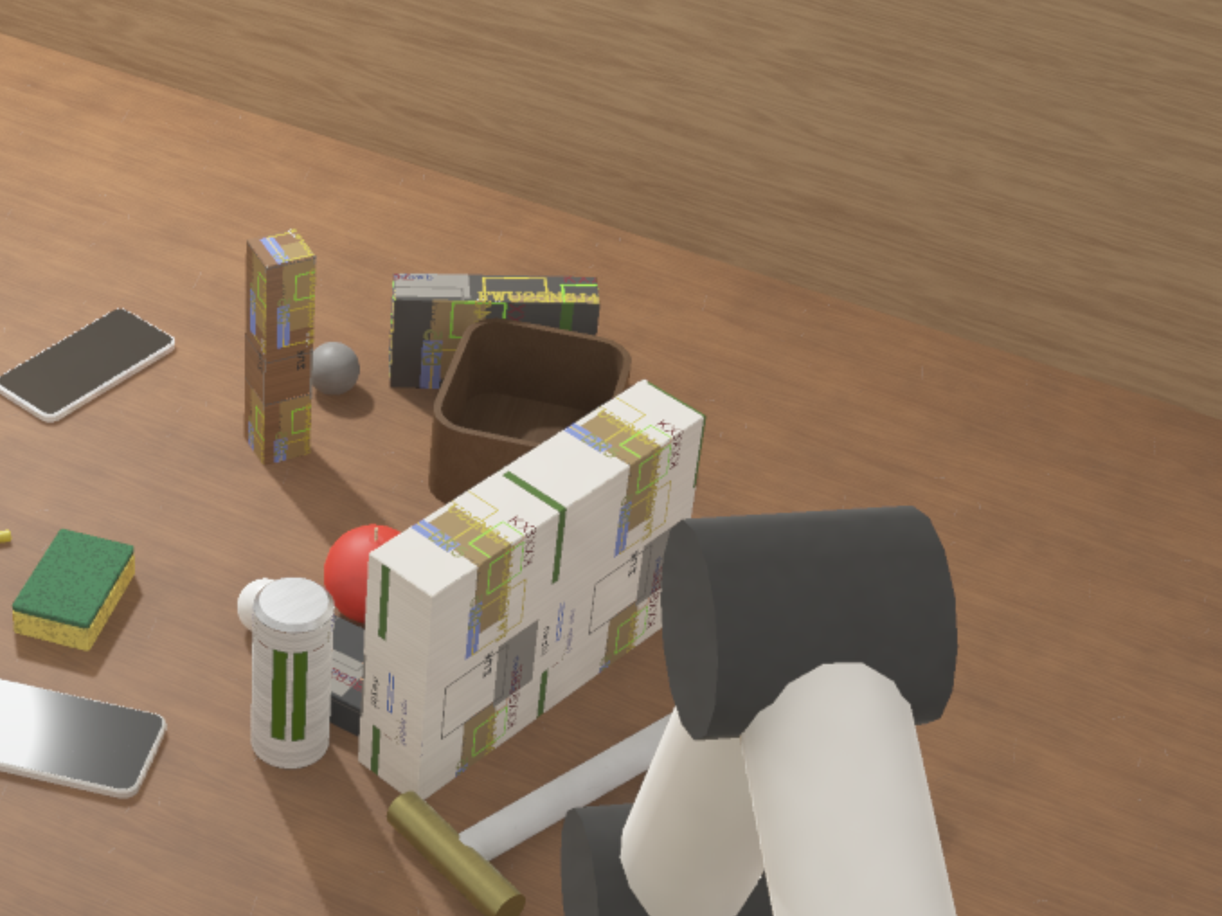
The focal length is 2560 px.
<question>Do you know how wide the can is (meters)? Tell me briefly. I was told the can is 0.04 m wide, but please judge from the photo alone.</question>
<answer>Probably around 0.05 m.</answer>
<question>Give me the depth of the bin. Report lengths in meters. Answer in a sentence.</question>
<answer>It's roughly 2.06 m from the lens.</answer>
